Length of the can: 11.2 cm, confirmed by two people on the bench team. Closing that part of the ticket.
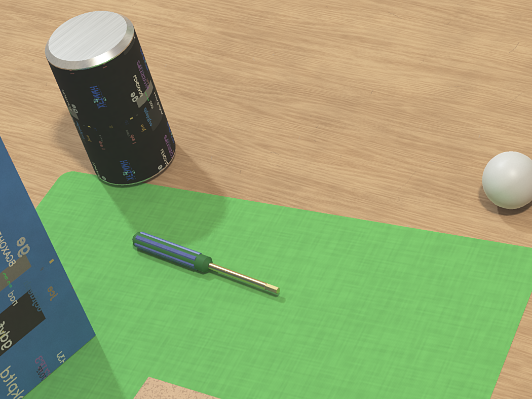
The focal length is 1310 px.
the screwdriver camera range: 77.5 cm
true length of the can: 11.2 cm
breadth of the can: 5.4 cm
